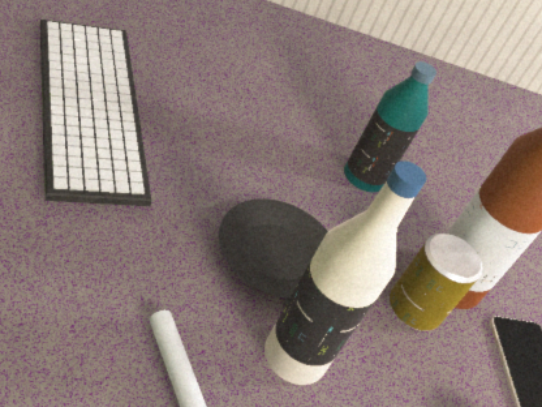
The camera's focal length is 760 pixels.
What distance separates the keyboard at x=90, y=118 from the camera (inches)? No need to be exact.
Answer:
Approximately 40 inches.
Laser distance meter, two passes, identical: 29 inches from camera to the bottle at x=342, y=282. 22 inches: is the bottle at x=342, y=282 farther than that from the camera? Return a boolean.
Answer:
True
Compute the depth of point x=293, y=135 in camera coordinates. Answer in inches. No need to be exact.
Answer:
Approximately 46 inches.
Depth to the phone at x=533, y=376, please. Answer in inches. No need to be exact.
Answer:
Approximately 38 inches.
